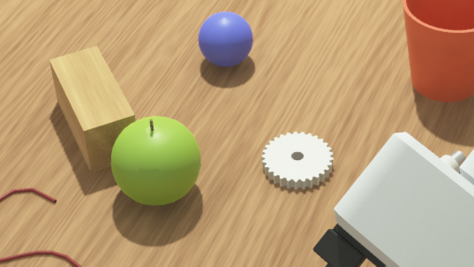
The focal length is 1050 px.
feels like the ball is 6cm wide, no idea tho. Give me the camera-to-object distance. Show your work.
Actual span ≈ 4.8 cm
Endpoints: (206, 20), (245, 58)
Span in pixels = sqrt((245 - 206)^2 + (58 - 20)^2) = 54 px
Depth = focal length * actual span / span in pixels = 1050 * 4.8 / 54 = 93.3 cm
